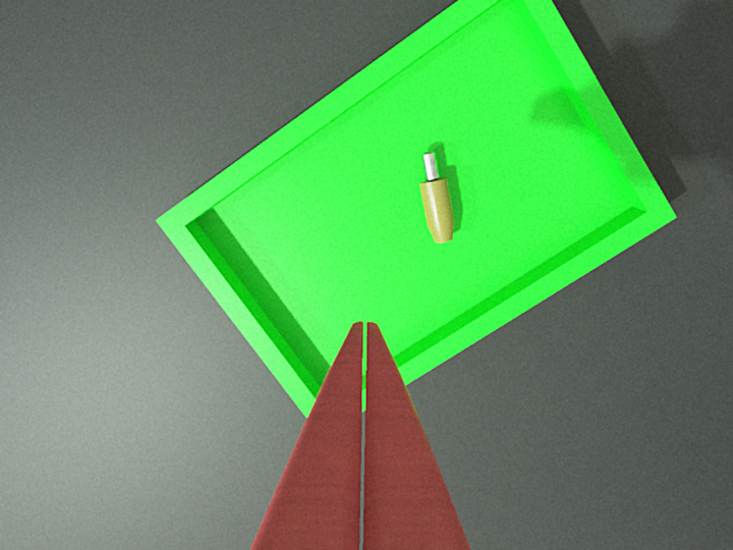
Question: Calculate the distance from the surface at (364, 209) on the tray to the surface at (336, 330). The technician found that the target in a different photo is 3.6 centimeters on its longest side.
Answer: Roughly 5.2 centimeters.

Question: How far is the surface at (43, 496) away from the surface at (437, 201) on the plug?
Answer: About 22.5 centimeters apart.

